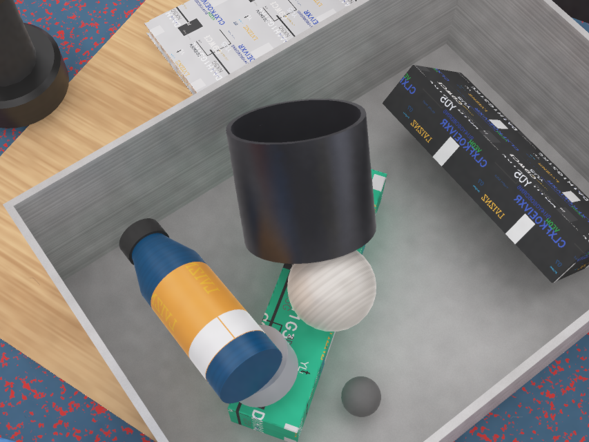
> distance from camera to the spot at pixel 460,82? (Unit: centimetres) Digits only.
61.4
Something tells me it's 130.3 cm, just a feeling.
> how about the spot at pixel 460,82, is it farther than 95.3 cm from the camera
no
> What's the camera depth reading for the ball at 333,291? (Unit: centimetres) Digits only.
48.4
